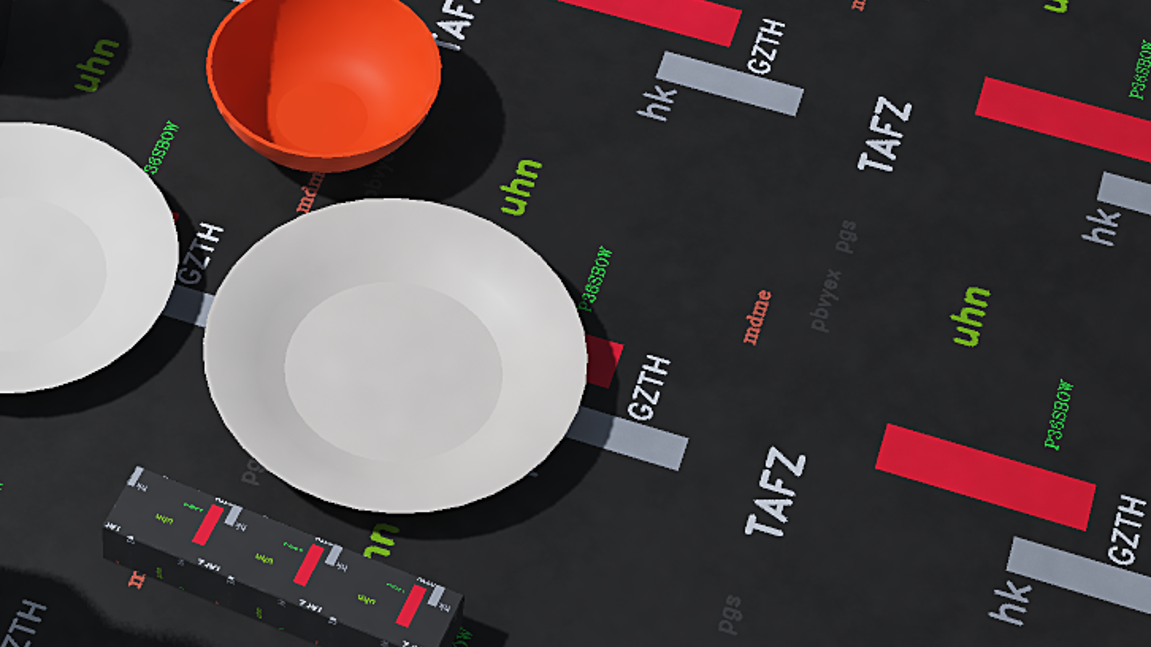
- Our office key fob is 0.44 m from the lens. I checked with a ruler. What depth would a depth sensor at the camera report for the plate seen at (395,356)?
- 1.93 m
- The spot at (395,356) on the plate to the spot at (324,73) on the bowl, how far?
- 0.22 m
